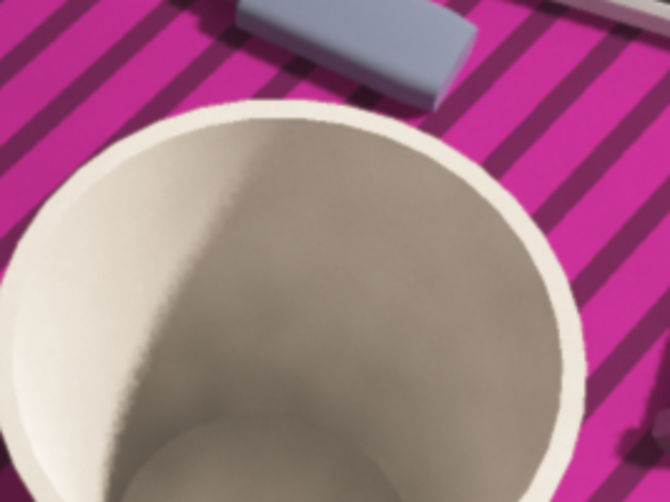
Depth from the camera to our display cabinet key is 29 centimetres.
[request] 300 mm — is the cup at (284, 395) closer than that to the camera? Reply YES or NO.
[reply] NO.
